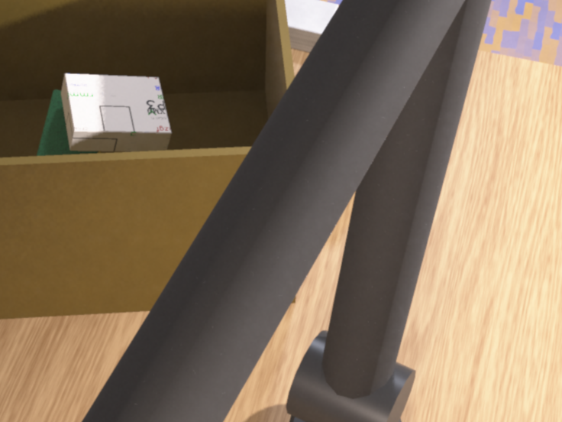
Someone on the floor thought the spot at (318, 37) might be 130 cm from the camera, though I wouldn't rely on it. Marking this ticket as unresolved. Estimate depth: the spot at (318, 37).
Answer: 132 cm
